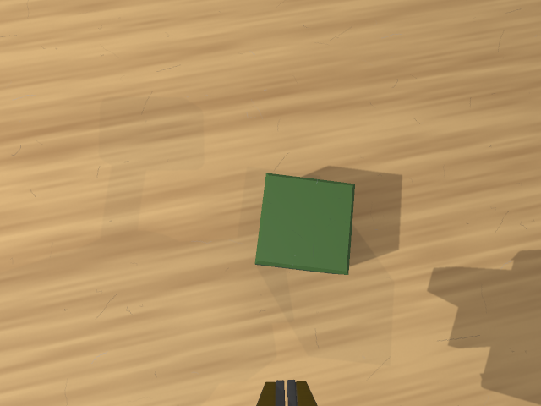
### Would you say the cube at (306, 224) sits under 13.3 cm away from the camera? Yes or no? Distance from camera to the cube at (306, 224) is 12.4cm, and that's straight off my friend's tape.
yes

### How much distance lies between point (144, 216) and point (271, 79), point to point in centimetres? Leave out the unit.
8.9

